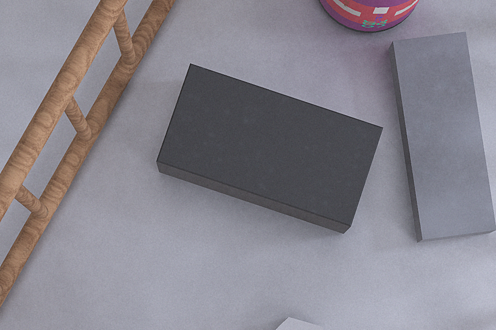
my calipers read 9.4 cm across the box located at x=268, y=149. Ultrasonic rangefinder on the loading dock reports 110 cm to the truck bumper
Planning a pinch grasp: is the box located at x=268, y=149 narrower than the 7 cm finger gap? Nope.
